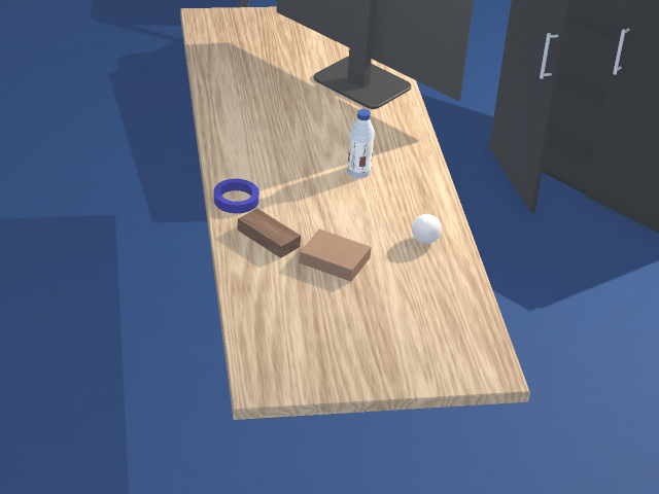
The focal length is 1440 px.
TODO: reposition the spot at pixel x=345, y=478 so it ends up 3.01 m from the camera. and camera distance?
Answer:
3.67 m, roughly.
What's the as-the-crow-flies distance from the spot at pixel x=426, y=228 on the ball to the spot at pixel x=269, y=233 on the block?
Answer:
Looks like 0.35 m.
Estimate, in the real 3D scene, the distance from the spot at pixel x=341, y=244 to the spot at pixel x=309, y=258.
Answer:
0.08 m or so.
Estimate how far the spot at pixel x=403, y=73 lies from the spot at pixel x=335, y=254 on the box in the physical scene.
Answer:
It comes to 0.71 m.
